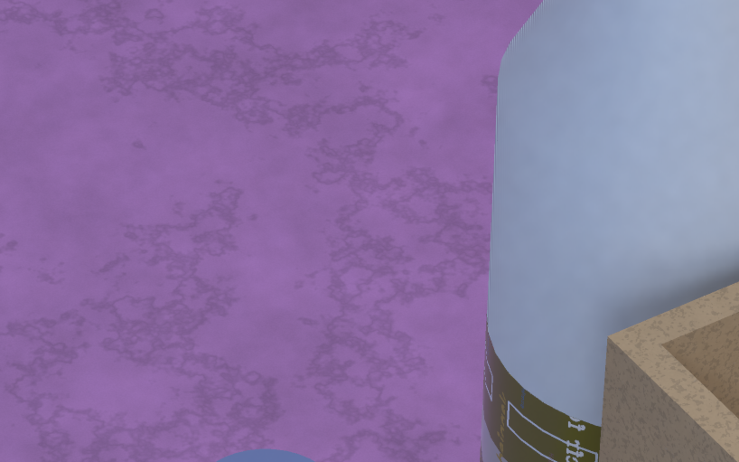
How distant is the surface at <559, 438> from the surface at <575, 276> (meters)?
about 0.055 m
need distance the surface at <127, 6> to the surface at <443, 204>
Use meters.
about 0.262 m
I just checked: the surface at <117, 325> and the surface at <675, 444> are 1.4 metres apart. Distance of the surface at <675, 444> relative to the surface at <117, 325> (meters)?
1.4 m
